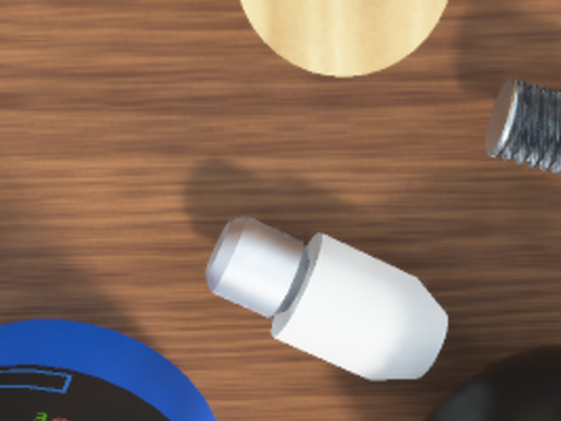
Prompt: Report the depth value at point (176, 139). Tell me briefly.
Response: Looks like 16.6 cm.

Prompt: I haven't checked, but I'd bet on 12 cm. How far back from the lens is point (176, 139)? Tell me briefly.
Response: Depth: 16.6 cm.

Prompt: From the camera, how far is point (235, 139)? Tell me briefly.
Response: 16.5 cm or so.

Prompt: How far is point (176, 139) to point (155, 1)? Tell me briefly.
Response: Around 2.2 cm, point to point.

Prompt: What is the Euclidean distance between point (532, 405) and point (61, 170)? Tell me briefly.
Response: ~8.3 cm

